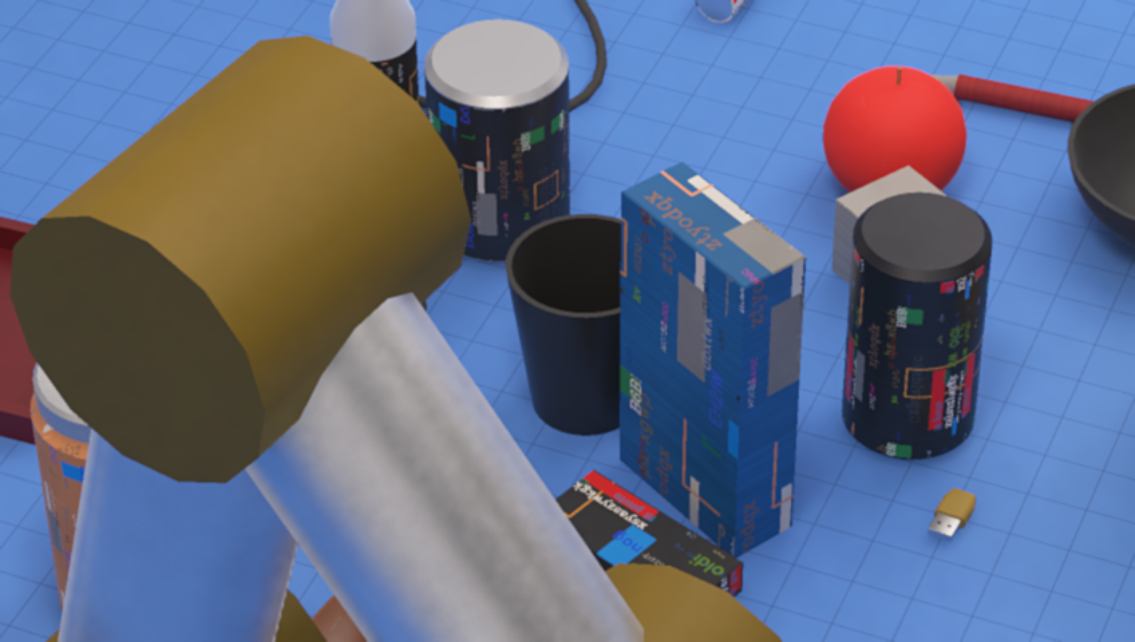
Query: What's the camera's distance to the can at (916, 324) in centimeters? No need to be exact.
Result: 157
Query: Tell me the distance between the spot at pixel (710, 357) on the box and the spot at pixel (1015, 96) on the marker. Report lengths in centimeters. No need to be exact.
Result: 39
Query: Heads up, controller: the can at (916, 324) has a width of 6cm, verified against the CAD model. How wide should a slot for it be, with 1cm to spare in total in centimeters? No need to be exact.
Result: 7
